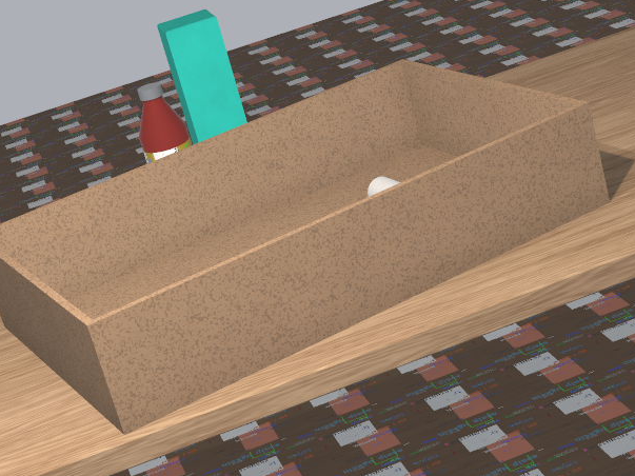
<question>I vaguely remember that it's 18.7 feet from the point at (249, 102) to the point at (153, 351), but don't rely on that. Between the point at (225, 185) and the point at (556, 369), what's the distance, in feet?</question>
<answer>4.7</answer>
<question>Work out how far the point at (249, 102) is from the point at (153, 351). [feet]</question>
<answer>13.5</answer>
